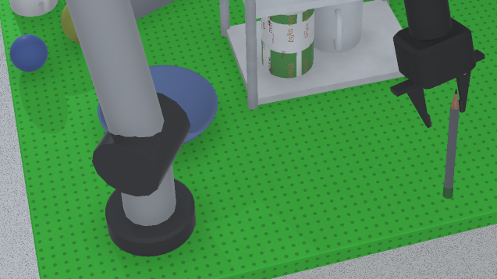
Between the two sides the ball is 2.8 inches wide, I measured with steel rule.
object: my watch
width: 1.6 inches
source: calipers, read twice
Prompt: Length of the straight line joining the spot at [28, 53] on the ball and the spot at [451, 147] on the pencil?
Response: approximately 37.3 inches

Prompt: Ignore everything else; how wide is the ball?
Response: 2.8 inches

